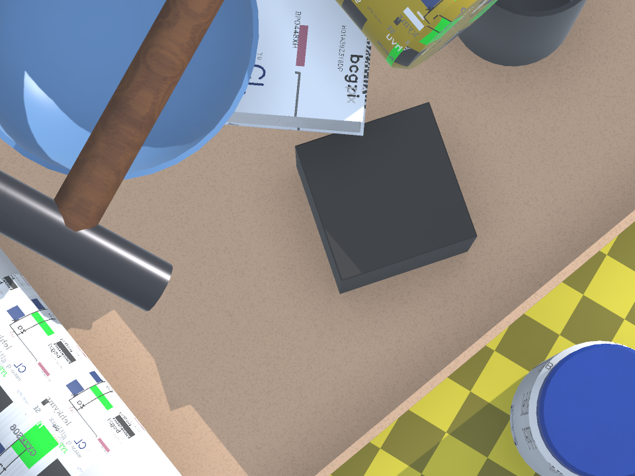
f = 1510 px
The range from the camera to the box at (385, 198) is 85.8cm.
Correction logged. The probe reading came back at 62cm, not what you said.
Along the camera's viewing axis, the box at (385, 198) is 62cm out.
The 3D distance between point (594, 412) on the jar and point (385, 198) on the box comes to 12.2cm.
